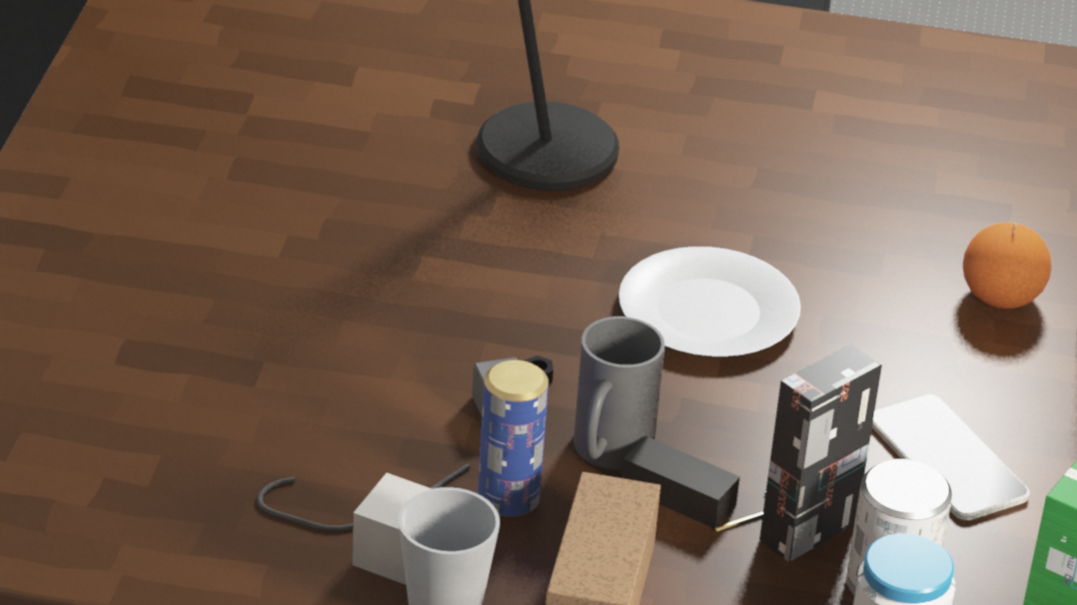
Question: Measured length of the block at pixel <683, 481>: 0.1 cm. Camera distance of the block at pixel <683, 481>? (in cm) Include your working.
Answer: 0.1 cm can't be right, so I'll go by the picture.
Actual size ≈ 10.2 cm
Opposite edges: (625, 458), (735, 506)
Size in pixels = √((735 − 625)² + (506 − 458)²) = 120 px
Focal length ≈ 3030 px
Distance from the camera = focal length × actual size ÷ size in pixels = 3030 × 10.2 ÷ 120 = 257.5 cm
